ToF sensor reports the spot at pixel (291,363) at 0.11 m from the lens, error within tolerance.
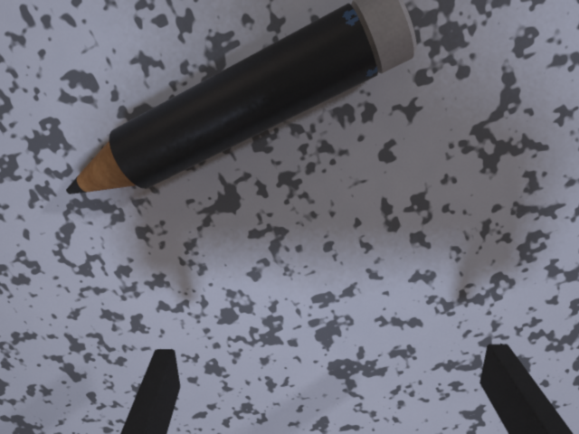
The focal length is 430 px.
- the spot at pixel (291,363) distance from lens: 0.11 m.
